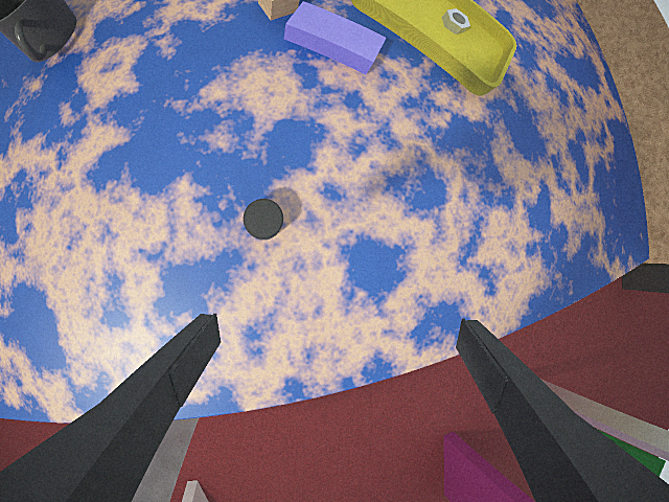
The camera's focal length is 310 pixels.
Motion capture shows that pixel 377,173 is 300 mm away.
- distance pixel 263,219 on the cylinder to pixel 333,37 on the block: 198 mm
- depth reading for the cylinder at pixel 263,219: 249 mm
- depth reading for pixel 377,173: 300 mm
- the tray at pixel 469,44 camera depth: 326 mm
